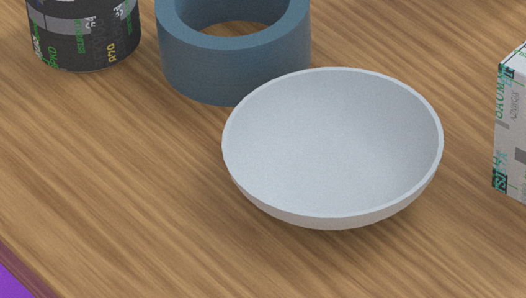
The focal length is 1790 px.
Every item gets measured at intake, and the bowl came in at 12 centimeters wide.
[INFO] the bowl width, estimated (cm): 12
